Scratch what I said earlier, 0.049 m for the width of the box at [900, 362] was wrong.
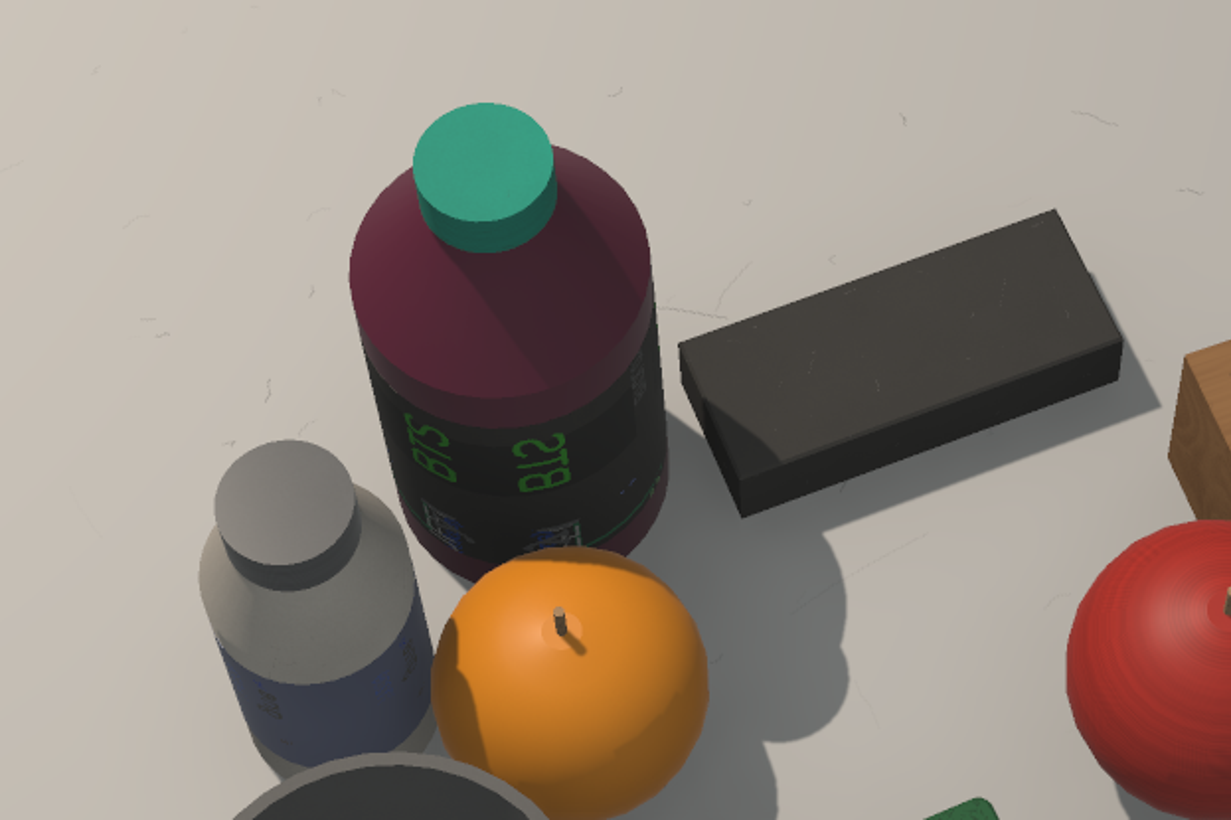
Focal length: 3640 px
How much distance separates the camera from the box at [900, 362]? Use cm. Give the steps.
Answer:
Physical span ≈ 4.5 cm
Opposite edges: (870, 276), (933, 446)
Span in pixels = √((933 − 870)² + (446 − 276)²) = 181 px
Distance = focal length × physical span / span in pixels = 3640 × 4.5 / 181 = 90.5 cm
